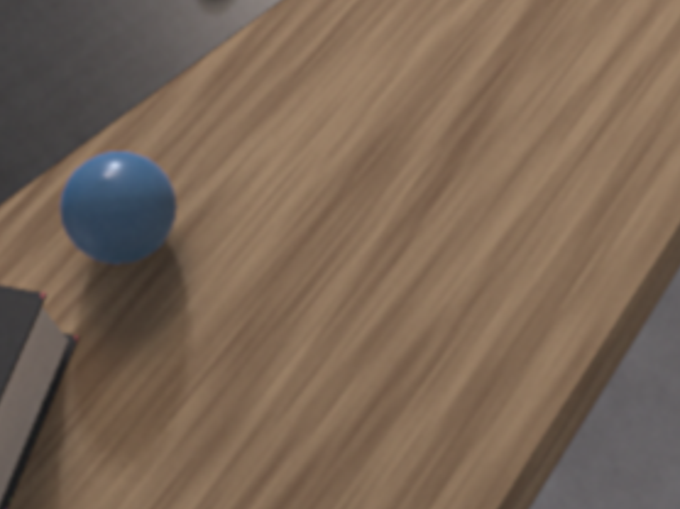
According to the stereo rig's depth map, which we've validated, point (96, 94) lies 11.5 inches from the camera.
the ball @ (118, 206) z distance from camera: 9.8 inches
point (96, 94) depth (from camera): 11.5 inches
